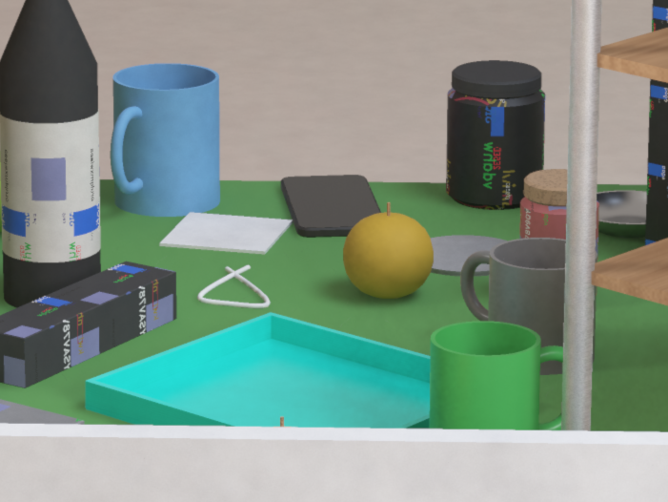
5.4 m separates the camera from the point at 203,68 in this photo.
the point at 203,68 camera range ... 5.4 m
